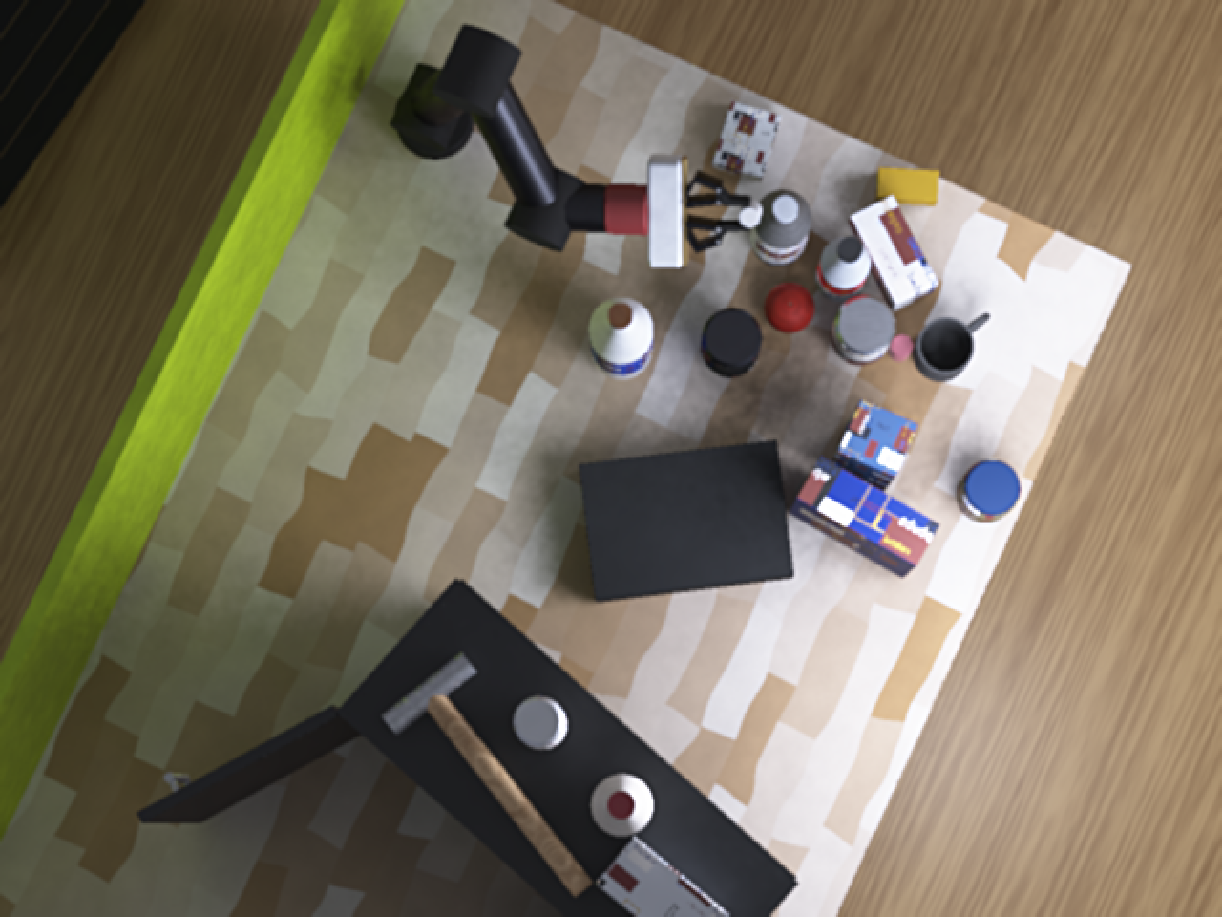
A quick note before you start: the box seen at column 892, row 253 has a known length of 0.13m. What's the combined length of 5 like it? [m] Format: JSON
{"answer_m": 0.65}
